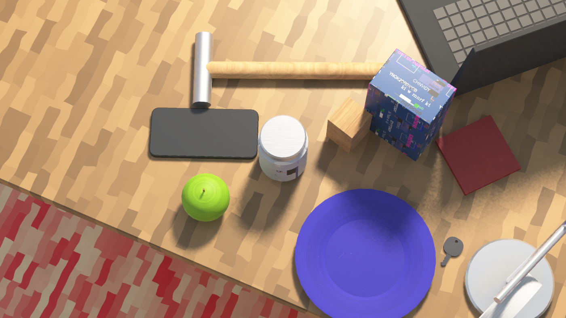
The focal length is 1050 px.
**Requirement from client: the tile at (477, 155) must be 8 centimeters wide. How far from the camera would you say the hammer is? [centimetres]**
153 centimeters.

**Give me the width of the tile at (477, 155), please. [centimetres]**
9 centimeters.

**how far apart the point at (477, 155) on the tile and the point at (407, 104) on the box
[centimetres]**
19 centimeters.

